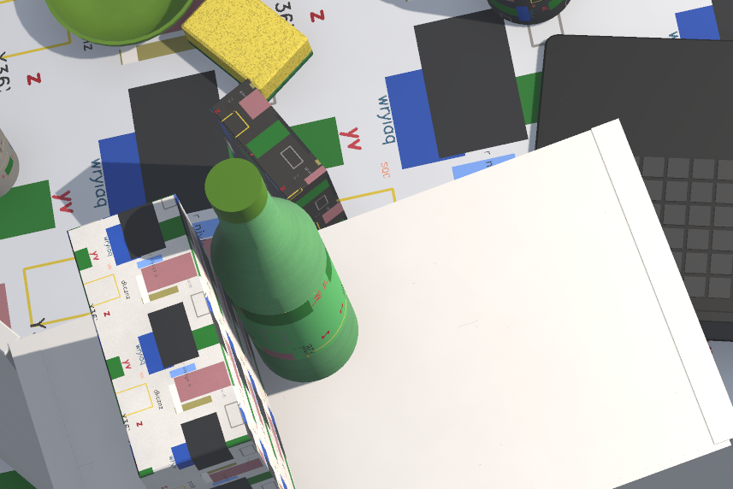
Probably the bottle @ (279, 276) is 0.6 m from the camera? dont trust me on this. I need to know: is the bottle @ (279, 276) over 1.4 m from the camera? yes
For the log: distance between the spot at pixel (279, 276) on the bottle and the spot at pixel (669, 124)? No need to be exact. about 0.9 m
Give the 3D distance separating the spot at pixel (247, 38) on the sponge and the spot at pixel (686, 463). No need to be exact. about 0.9 m
